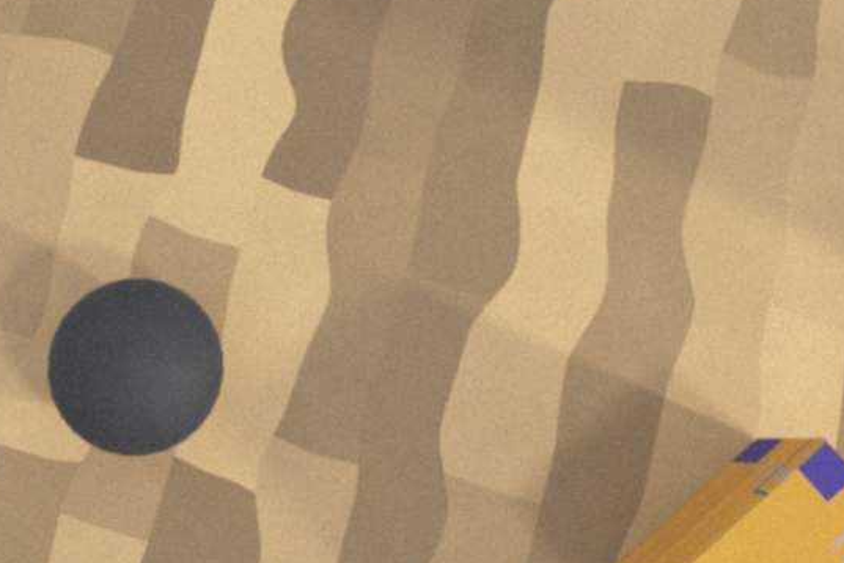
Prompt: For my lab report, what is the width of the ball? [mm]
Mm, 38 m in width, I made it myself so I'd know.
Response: It looks closer to 38 millimeters, so I'd double-check that 38 m.

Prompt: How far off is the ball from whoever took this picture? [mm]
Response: Approx. 265 millimeters

